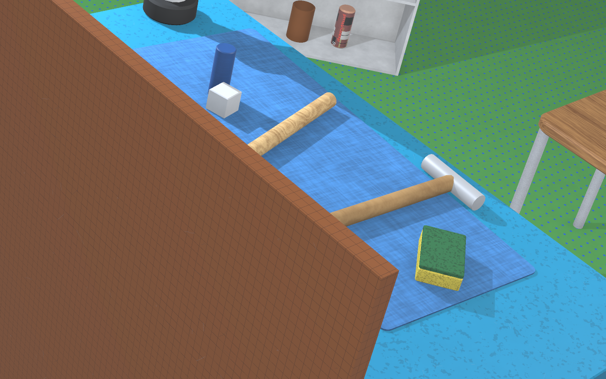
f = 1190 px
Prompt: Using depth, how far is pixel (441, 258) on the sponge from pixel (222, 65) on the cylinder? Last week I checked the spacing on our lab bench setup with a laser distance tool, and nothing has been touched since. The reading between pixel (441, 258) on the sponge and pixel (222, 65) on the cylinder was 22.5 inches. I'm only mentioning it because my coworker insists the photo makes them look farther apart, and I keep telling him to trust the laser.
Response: According to the information above, 22.5 inches.

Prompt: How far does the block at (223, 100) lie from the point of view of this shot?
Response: That's 85.5 inches.

